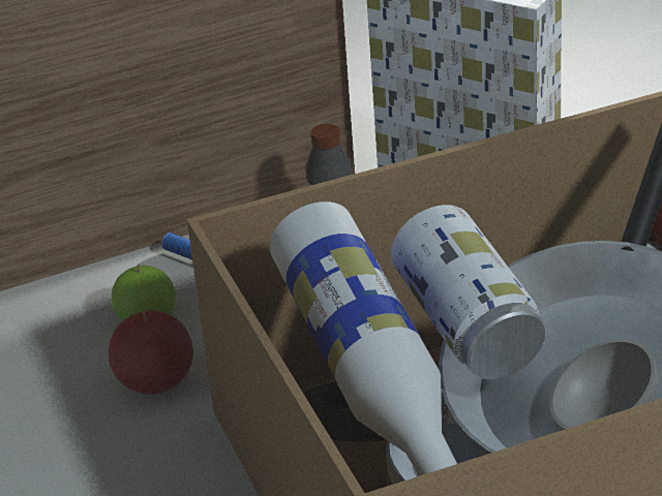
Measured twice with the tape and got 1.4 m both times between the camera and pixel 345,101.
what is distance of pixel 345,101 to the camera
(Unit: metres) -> No need to estimate: it's 1.4 m.
